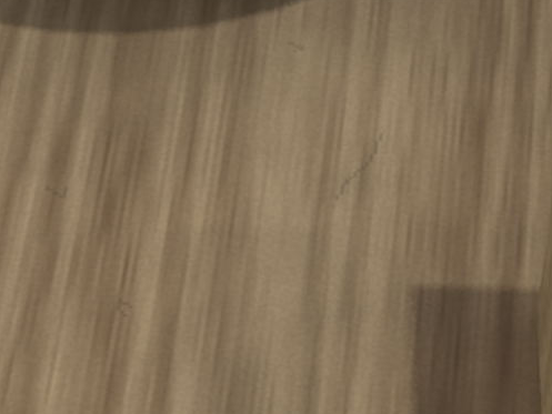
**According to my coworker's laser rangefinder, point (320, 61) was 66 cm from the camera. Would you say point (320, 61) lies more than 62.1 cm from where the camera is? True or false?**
True.

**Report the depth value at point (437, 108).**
65.1 cm.

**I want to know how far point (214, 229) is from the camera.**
62.7 cm.

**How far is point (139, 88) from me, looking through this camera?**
65.4 cm.

